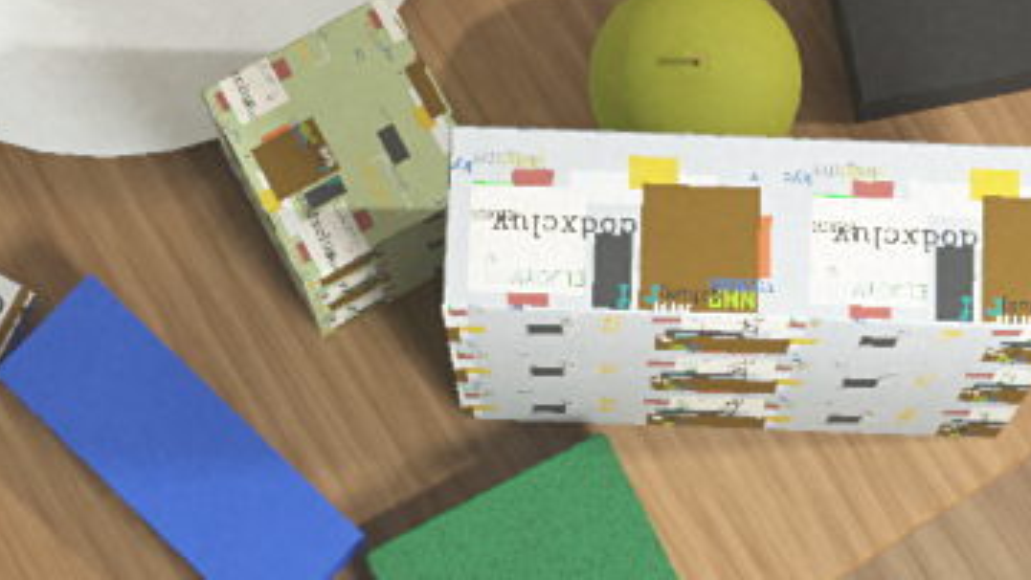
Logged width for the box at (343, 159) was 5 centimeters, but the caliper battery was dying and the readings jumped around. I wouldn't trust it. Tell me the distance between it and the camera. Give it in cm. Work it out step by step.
Actual size ≈ 7.1 cm
Edge pixels: (258, 215), (448, 114)
Apparent size = √((448 − 258)² + (215 − 114)²) = 215 px
Focal length ≈ 4940 px
Distance = focal length × actual size ÷ apparent size = 4940 × 7.1 ÷ 215 = 163.1 cm
